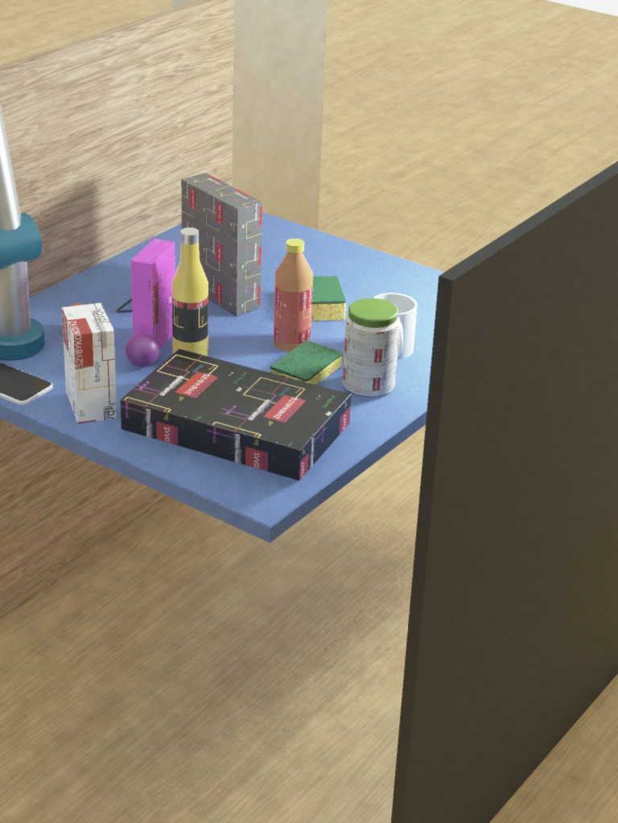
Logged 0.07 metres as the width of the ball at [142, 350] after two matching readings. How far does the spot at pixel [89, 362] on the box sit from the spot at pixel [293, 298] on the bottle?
approx. 0.51 metres
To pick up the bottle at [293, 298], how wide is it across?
approx. 0.08 metres
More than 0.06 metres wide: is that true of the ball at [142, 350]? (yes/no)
yes
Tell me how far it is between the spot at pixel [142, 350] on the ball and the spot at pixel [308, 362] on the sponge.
approx. 0.35 metres
